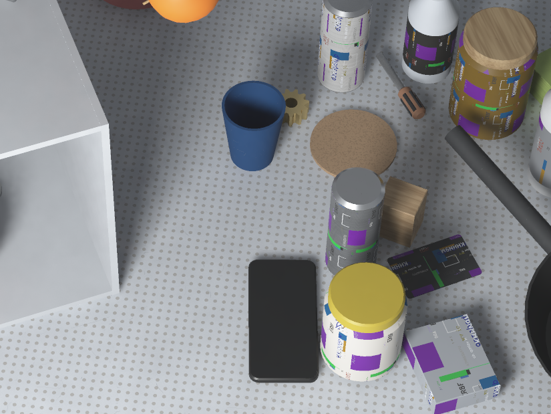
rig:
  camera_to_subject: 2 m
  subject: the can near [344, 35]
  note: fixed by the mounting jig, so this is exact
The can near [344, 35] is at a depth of 2 m.
